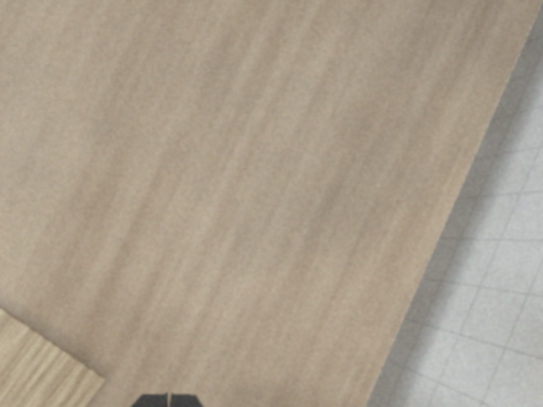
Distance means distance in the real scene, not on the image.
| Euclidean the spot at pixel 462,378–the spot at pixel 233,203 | 5.8 inches |
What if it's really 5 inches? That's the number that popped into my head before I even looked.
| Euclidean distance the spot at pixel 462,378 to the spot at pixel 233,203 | 5.8 inches |
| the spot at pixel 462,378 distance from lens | 8.9 inches |
